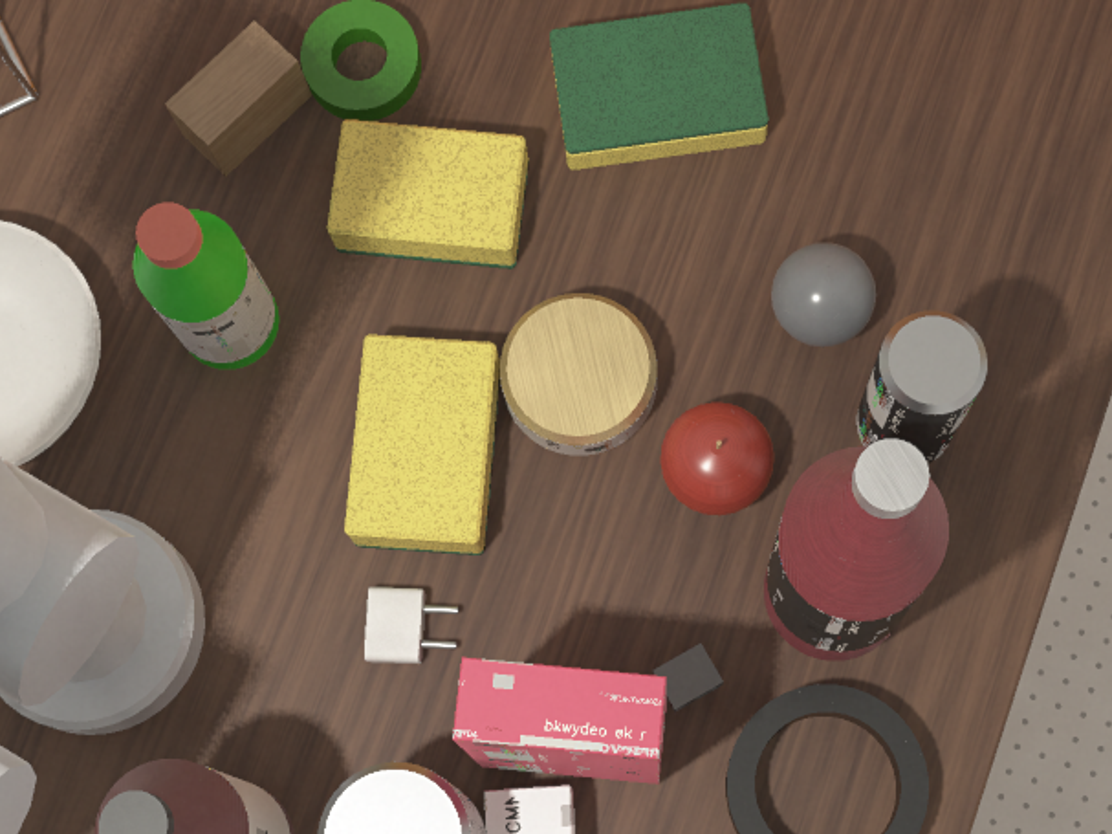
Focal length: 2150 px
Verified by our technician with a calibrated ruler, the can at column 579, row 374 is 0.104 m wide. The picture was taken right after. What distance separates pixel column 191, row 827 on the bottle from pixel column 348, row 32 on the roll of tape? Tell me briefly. 0.602 m
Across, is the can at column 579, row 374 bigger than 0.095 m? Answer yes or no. yes
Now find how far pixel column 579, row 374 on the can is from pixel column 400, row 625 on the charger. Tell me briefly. 0.205 m
